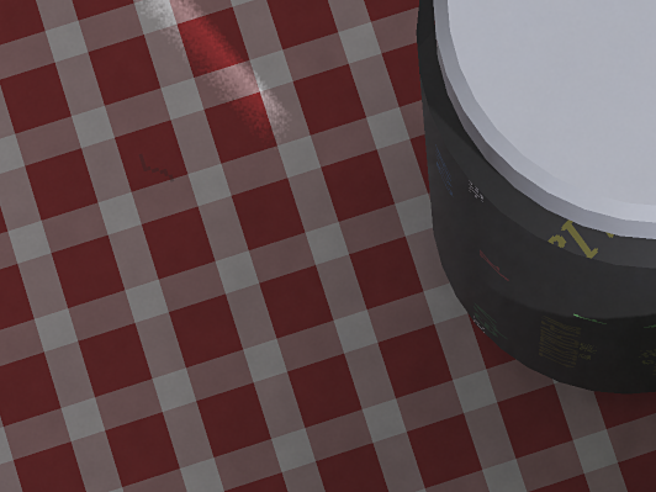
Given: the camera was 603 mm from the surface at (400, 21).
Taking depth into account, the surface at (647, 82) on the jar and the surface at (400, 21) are 153 mm apart.
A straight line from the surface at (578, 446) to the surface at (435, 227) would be 50 mm long.
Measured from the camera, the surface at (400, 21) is 603 mm away.
